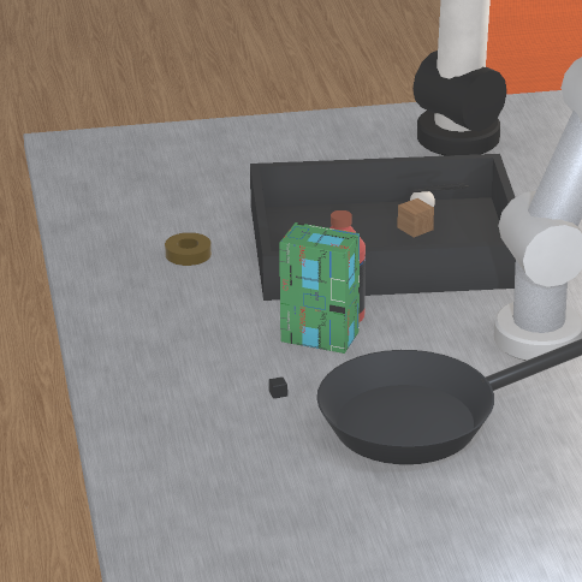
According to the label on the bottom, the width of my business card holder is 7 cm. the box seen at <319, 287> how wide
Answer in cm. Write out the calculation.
Depth ≈ 322.8 cm
Edge pixels: (280, 287), (358, 287)
Apparent size = 358 - 280 = 78 px
Focal length ≈ 2280 px
Actual size = depth * apparent size / focal length = 322.8 * 78 / 2280 = 11.0 cm
